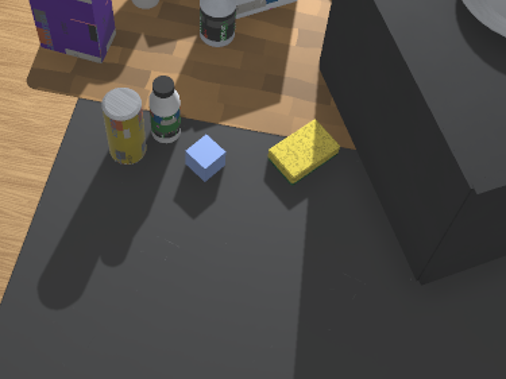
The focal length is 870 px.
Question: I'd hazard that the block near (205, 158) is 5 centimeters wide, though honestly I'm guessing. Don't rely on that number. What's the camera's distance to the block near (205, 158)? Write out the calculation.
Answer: Real size ≈ 5.1 cm
Endpoints: (193, 170), (218, 145)
Size in the image = √((218 − 193)² + (170 − 145)²) = 35 px
Distance from the camera = focal length × real size ÷ size in the image = 870 × 5.1 ÷ 35 = 126.8 cm
